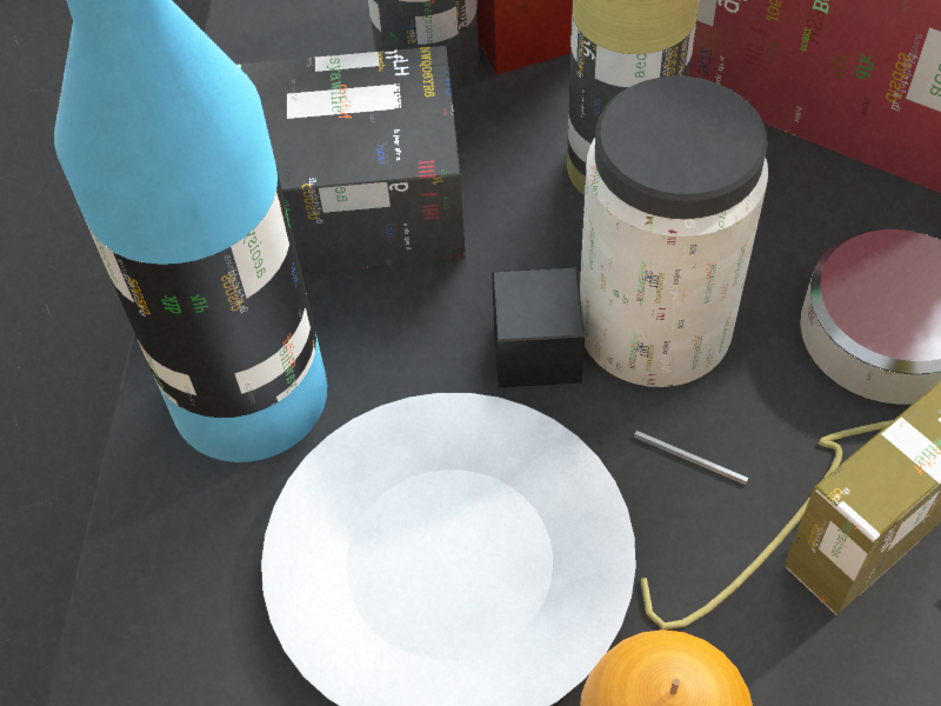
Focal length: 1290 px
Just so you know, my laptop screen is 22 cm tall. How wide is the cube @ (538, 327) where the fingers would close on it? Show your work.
Distance from the camera ≈ 59.1 cm
Opposite edges: (494, 330), (582, 325)
Apparent size = √((582 - 494)² + (330 - 325)²) = 88 px
Physical size = distance from the camera × apparent size / focal length = 59.1 × 88 / 1290 = 4.0 cm
